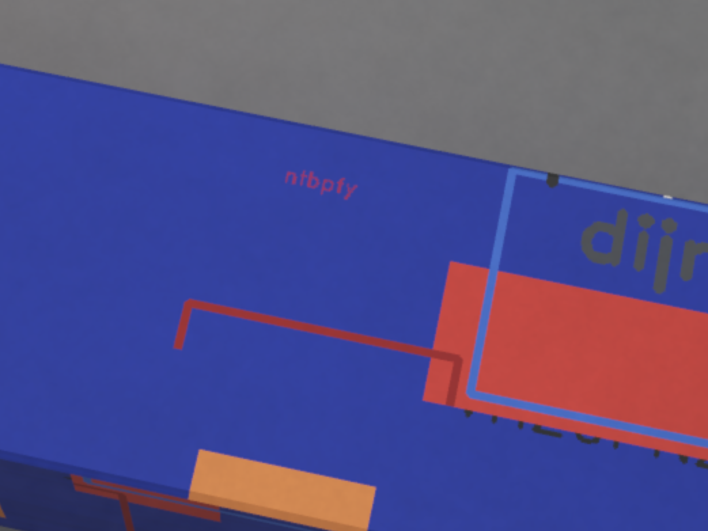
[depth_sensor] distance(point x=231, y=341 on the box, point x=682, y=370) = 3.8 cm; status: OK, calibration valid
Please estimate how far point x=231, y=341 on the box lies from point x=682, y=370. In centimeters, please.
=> 3.8
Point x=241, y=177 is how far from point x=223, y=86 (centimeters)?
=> 3.6
